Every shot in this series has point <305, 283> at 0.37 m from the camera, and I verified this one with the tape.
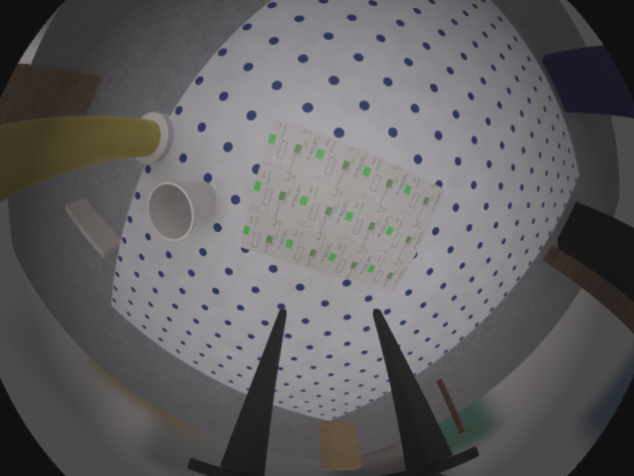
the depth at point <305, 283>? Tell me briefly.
The camera is 0.37 m from point <305, 283>.
